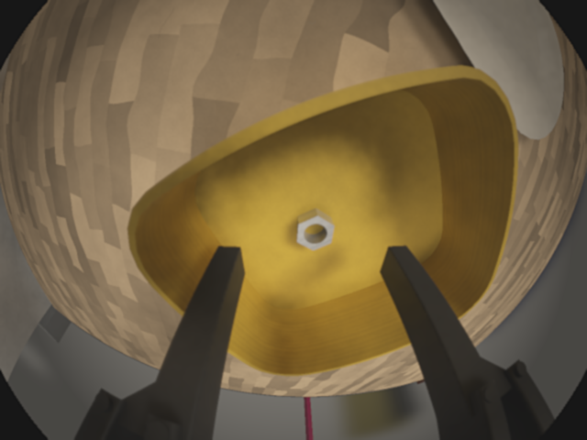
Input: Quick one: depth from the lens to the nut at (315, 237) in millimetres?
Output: Around 99 millimetres.
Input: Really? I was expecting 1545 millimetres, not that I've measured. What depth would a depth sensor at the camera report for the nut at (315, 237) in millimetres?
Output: It's 99 millimetres away.
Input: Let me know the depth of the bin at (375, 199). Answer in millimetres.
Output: The camera is 94 millimetres from the bin at (375, 199).
